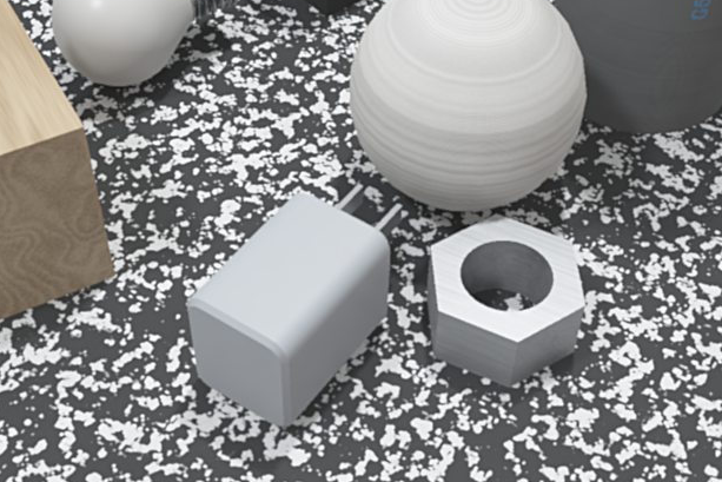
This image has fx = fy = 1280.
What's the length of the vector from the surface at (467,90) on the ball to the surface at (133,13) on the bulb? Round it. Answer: 11cm.
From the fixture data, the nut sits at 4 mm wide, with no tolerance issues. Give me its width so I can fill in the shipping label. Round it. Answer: 4 mm can't be right. It looks like about 4cm.
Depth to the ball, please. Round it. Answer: 33cm.
